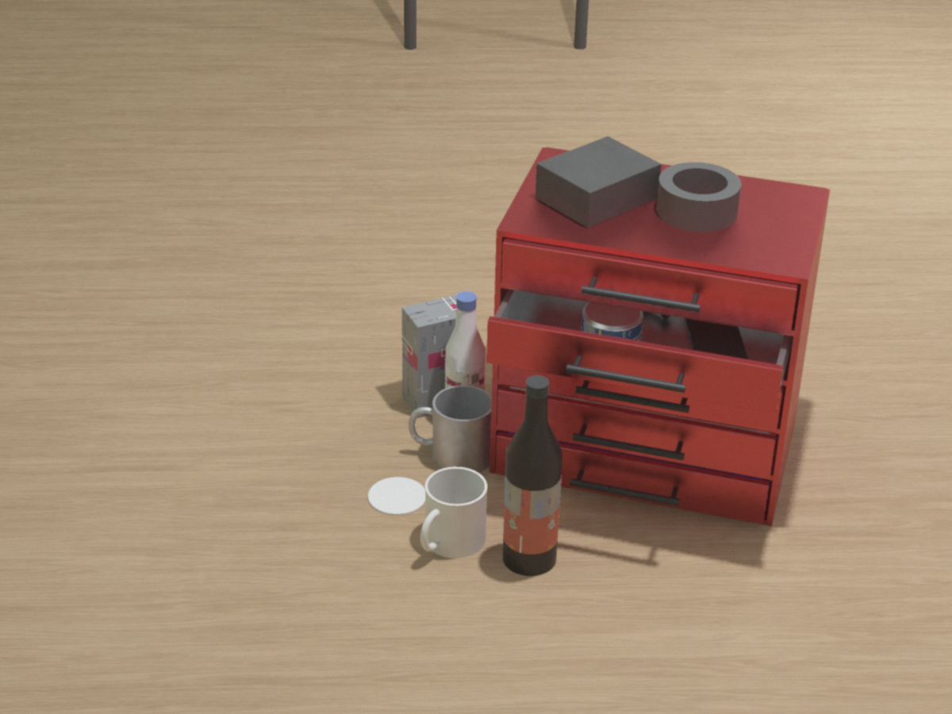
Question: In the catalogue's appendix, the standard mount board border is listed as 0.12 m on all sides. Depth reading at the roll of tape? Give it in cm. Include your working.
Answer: Real size ~ 11.0 cm
Edges: (657, 193), (739, 200)
Size in pixels = sqrt((739 - 657)**2 + (200 - 193)**2) = 82 px
Focal length ~ 1720 px
Depth = focal length * real size / size in pixels = 1720 * 11.0 / 82 = 230.7 cm
